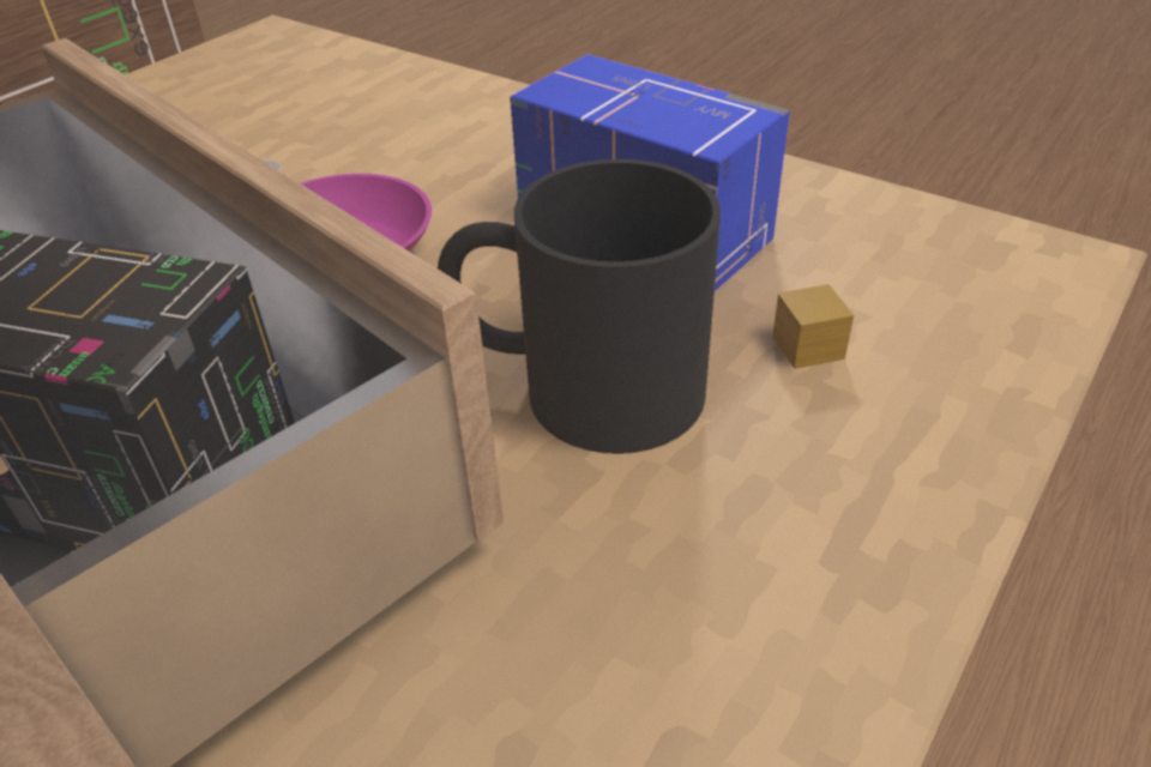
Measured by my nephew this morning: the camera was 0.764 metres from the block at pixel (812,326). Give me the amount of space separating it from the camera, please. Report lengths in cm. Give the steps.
Depth: about 76.4 cm (from the question)
Answer: 76.4 cm
